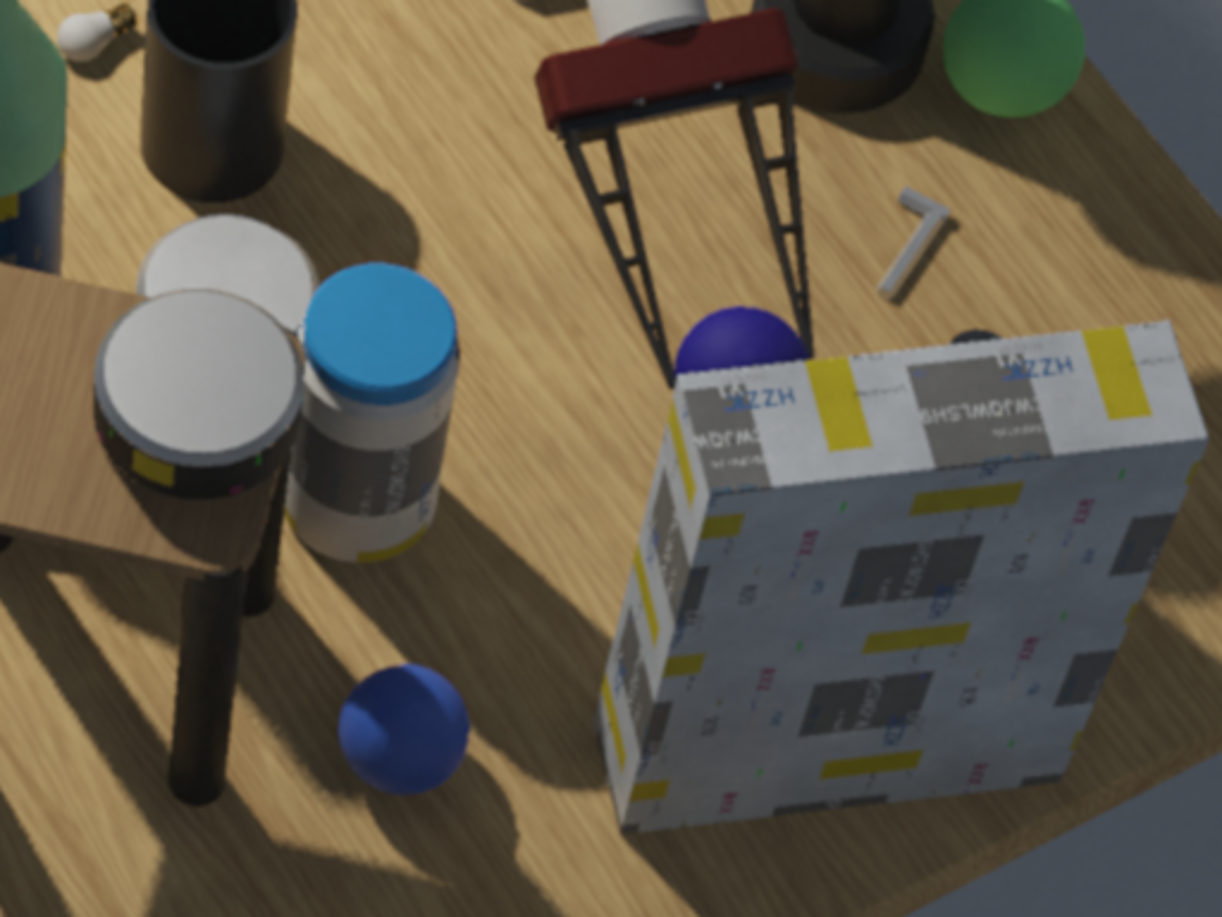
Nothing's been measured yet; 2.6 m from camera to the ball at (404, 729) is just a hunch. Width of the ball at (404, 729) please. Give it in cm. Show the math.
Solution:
Depth ≈ 195.2 cm
Edge pixels: (359, 684), (450, 775)
Span in pixels = √((450 − 359)² + (775 − 684)²) = 129 px
Focal length ≈ 4530 px
True span = depth × span in pixels / focal length = 195.2 × 129 / 4530 = 5.6 cm
